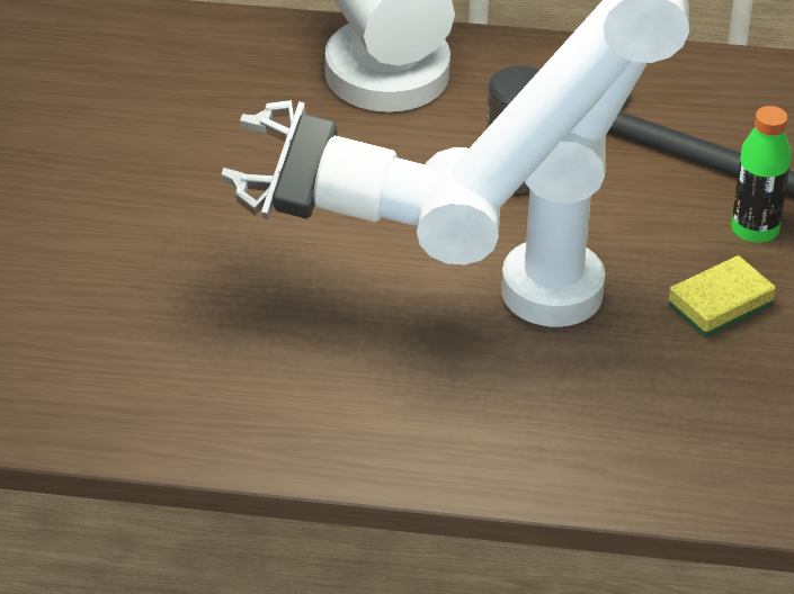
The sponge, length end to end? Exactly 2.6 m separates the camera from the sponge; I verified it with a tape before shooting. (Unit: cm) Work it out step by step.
Distance ≈ 260.0 cm (as stated)
Edge pixels: (680, 315), (762, 276)
Apparent size = √((762 - 680)² + (315 - 276)²) = 91 px
Focal length ≈ 2700 px
Actual size = distance · apparent size / focal length = 260.0 · 91 / 2700 = 8.8 cm
